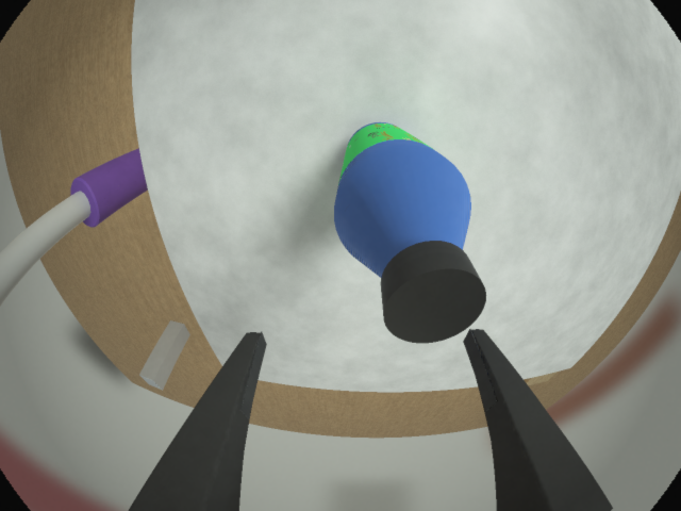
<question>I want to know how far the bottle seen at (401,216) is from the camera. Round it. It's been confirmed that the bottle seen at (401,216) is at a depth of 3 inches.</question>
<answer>3 inches.</answer>
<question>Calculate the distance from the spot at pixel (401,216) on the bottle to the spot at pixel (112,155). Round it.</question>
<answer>70 inches.</answer>
